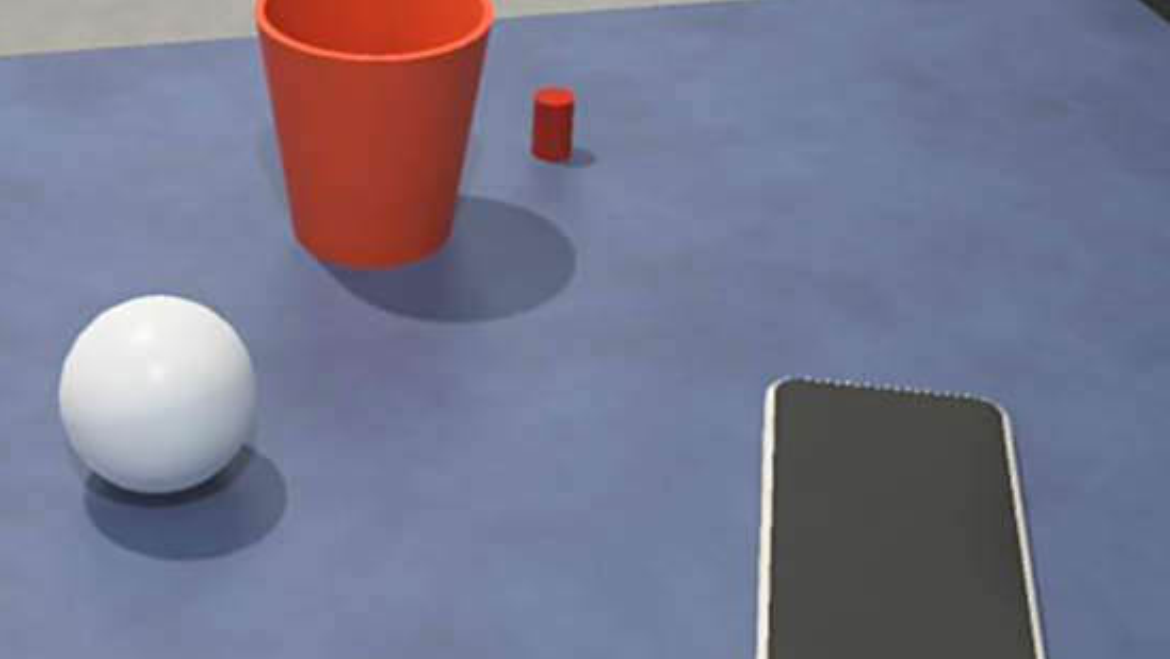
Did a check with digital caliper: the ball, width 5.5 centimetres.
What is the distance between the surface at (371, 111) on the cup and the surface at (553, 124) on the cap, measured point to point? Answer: 12.3 centimetres
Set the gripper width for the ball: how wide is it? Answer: 5.5 centimetres
